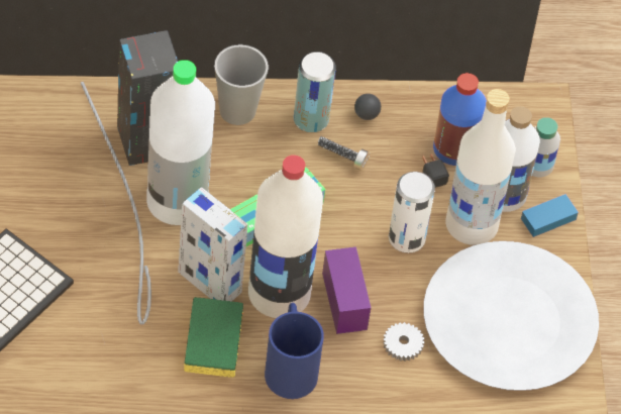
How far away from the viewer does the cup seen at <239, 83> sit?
4.07 m
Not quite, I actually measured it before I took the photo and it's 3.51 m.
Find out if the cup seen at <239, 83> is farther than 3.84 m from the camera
no
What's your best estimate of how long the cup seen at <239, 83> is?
0.1 m
